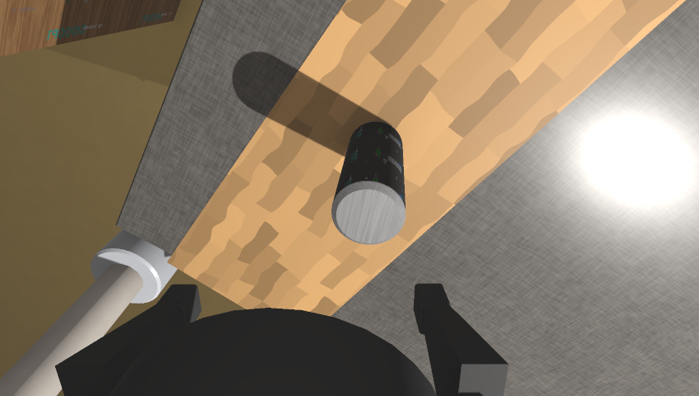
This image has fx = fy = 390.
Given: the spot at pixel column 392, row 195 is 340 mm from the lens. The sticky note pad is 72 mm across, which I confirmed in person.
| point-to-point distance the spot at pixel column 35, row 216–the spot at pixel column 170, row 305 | 2192 mm |
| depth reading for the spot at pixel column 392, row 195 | 340 mm |
